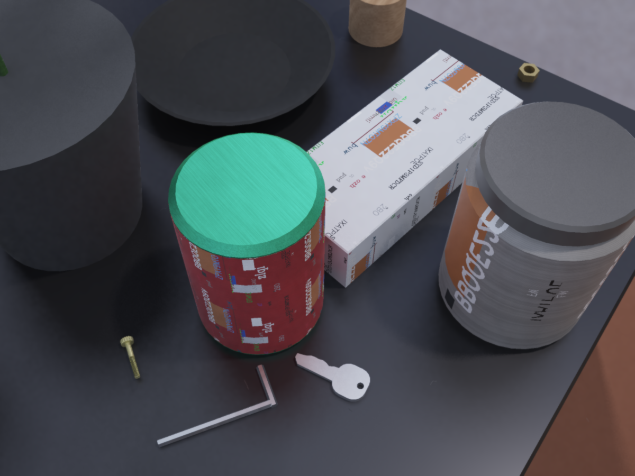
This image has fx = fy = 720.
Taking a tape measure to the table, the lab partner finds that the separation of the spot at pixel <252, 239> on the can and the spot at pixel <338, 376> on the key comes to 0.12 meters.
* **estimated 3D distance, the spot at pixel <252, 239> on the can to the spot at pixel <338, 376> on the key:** 0.12 meters
